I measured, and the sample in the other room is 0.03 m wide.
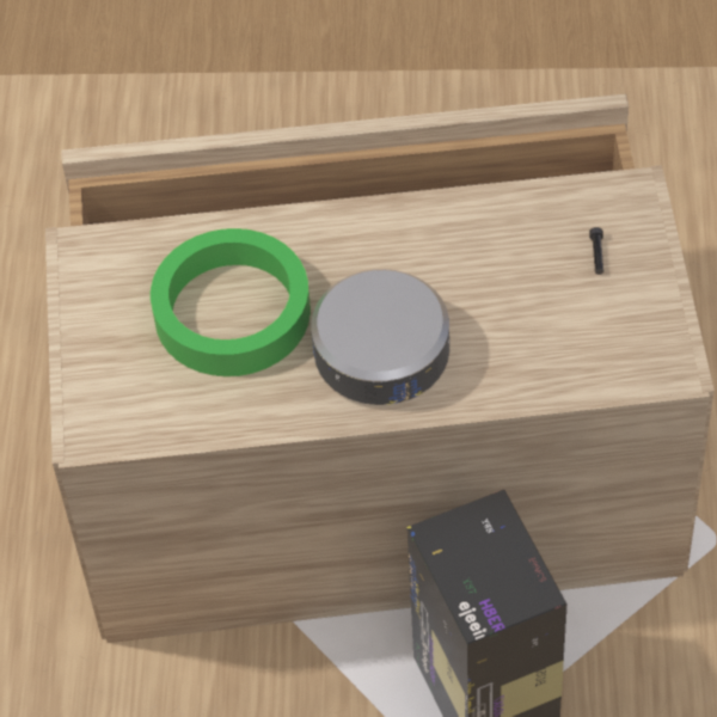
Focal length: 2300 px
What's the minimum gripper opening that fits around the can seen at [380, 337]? 0.08 m
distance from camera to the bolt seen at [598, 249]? 1.48 m
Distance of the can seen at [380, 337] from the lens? 1.4 m
